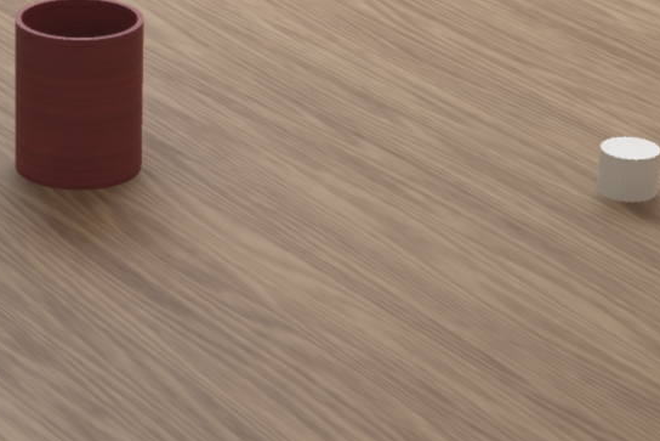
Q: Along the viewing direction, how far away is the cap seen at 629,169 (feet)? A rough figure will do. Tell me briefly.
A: 5 feet or so.
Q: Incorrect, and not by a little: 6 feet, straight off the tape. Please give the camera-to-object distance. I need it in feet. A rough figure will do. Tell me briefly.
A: The stated value is 6 feet.
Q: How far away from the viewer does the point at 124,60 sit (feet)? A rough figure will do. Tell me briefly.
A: It's 6 feet away.
